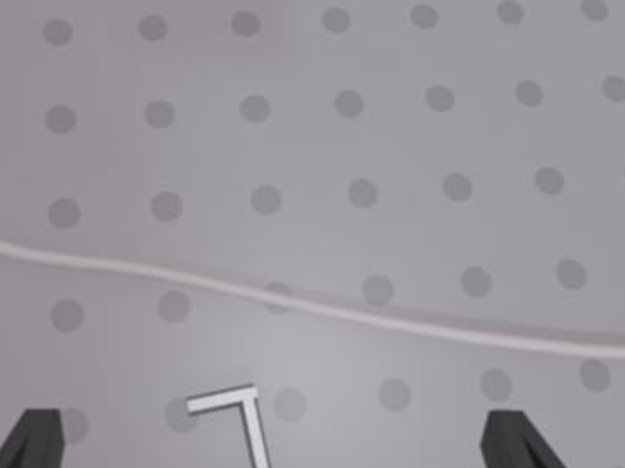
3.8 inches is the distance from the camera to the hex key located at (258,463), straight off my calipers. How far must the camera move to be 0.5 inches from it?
3.3 inches.

